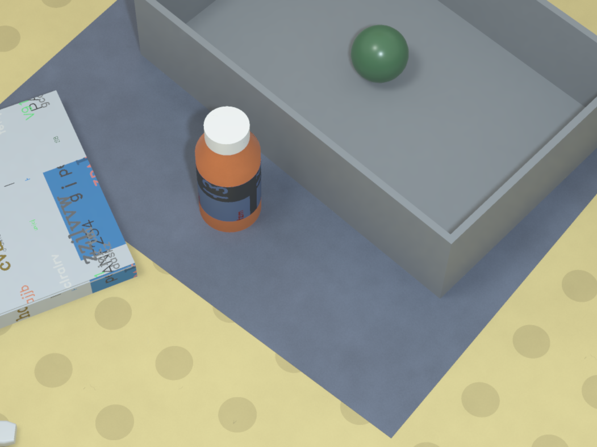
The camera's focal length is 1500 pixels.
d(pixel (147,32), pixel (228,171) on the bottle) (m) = 0.163
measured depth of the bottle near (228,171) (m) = 0.989
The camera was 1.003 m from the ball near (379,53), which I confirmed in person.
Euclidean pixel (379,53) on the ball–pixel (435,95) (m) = 0.055
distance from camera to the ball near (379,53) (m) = 1.003
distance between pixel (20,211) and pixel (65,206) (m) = 0.029
